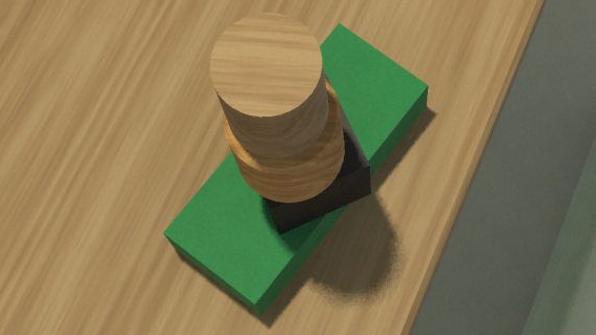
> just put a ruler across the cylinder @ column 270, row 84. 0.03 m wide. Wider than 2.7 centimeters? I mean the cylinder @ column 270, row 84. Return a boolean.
True
